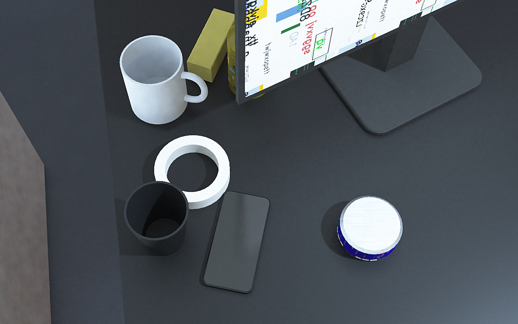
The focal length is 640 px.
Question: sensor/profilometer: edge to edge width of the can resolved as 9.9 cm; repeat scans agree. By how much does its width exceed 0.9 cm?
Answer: That comes to 9 cm.

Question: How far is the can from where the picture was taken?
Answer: 101.2 cm from the camera.

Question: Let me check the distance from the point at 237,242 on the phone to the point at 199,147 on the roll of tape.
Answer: Straight line: 18.2 cm.

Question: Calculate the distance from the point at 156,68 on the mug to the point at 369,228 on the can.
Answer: It comes to 47.9 cm.

